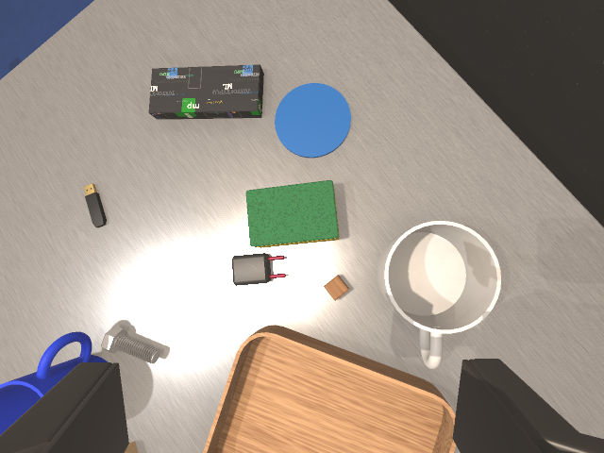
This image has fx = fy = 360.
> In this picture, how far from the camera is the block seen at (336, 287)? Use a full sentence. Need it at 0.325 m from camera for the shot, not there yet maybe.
The block seen at (336, 287) sits 0.363 m from the camera.
